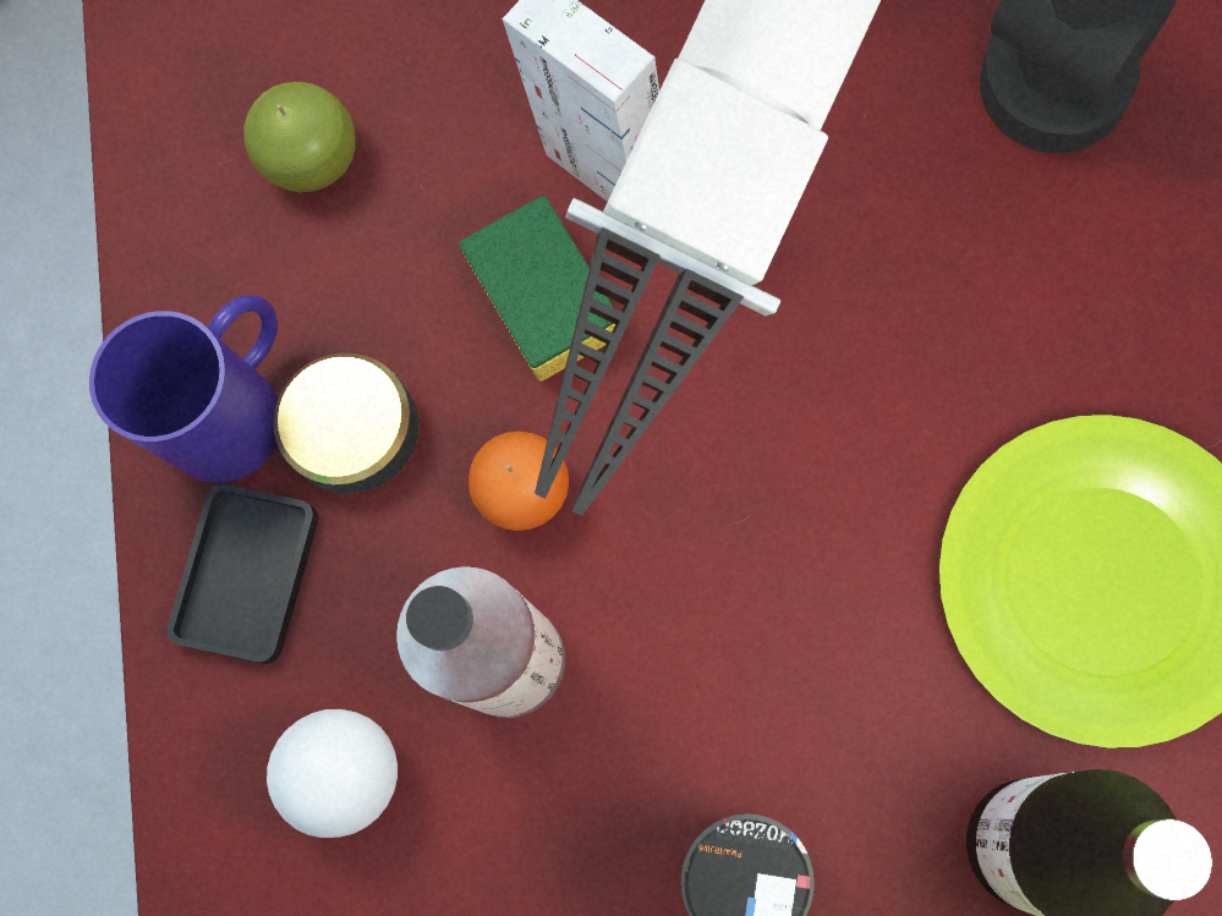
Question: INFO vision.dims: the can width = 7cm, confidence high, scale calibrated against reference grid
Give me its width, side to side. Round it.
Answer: 7cm

